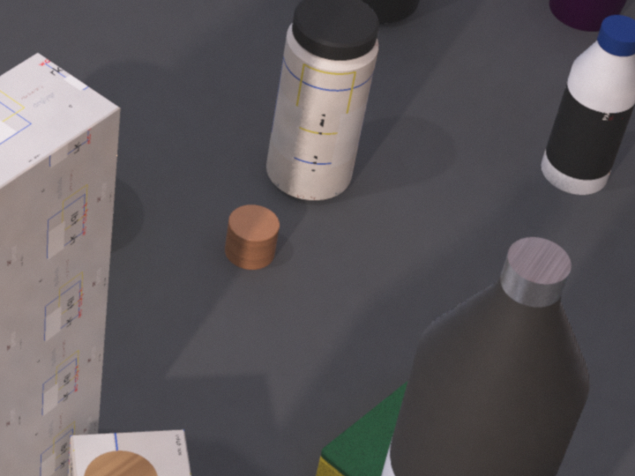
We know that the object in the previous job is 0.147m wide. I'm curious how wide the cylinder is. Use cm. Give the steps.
Depth ≈ 119.6 cm
Opposite edges: (227, 233), (276, 241)
Apparent size = √((276 − 227)² + (241 − 233)²) = 50 px
Focal length ≈ 1740 px
Physical size = depth × apparent size ÷ focal length = 119.6 × 50 ÷ 1740 = 3.4 cm
